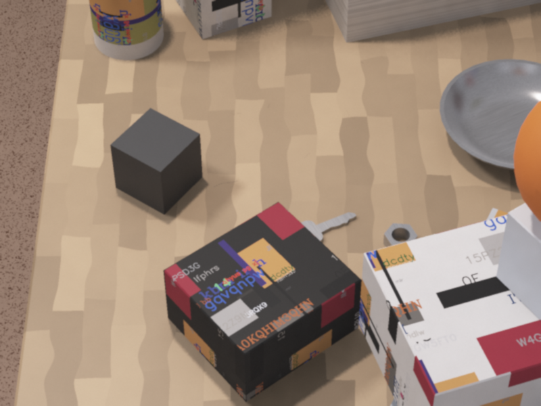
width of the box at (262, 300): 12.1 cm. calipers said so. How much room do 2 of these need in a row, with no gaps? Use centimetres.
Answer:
It works out to 24.2 cm.
